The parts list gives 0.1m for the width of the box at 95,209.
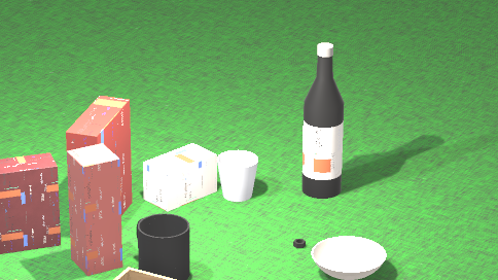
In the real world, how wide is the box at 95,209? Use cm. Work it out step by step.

Physical size = 10.0 cm (as stated)
There's nothing to calculate: the width is 10.0 cm.
